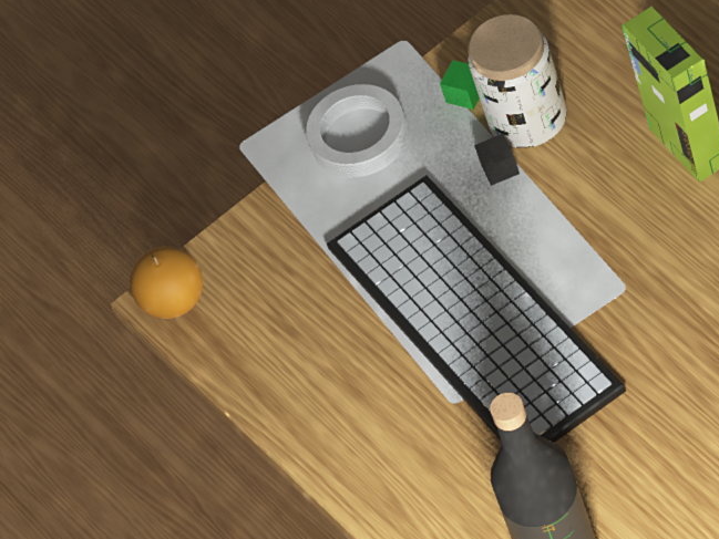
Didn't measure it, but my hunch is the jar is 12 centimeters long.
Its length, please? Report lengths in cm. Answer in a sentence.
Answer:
That's around 15 centimeters.
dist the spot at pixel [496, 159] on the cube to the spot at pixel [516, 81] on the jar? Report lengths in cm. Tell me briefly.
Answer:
Looks like 10 centimeters.
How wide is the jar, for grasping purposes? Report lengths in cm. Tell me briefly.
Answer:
8 centimeters
